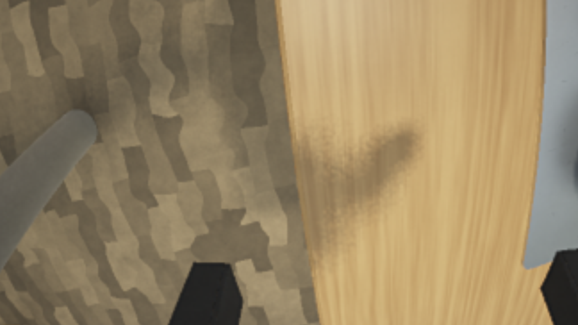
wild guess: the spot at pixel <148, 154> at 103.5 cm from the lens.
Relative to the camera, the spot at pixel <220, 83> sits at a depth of 80.1 cm.
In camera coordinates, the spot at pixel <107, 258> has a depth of 96.2 cm.
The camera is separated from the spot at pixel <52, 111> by 79.2 cm.
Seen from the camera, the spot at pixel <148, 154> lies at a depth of 85.4 cm.
